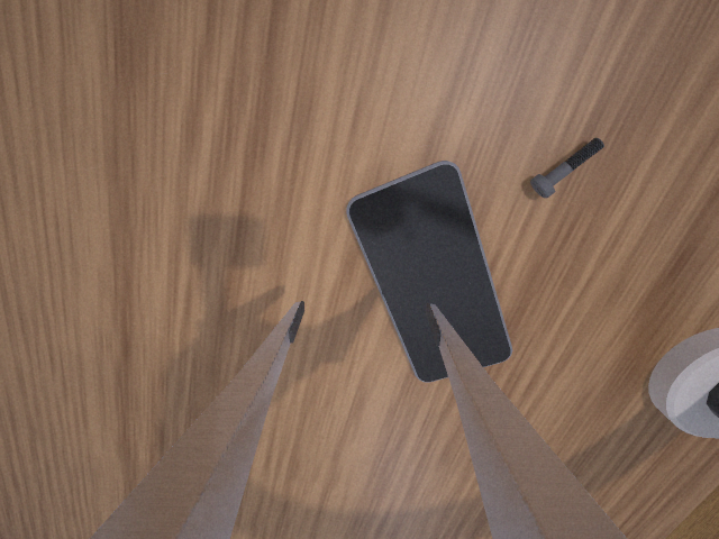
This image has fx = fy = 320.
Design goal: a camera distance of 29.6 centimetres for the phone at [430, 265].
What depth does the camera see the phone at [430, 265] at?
22.2 centimetres
